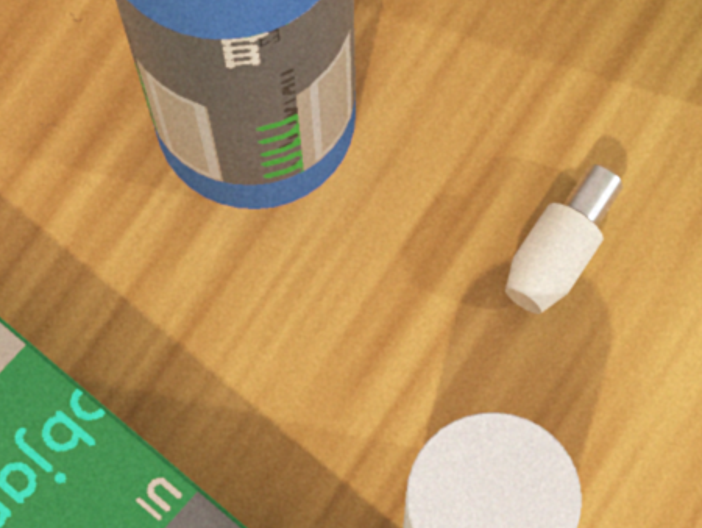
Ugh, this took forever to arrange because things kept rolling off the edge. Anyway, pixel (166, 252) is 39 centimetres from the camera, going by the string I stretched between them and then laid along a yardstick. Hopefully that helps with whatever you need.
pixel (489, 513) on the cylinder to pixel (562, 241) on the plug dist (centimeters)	7.4
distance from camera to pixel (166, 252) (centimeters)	39
